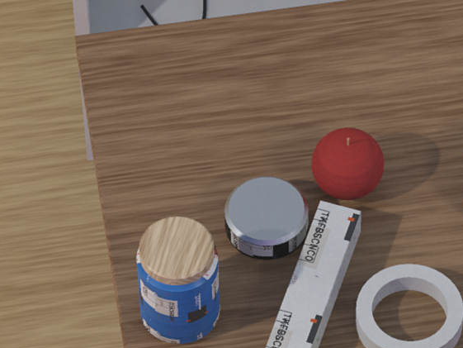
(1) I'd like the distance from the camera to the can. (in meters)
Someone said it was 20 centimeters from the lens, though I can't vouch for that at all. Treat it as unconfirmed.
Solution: About 3.45 m
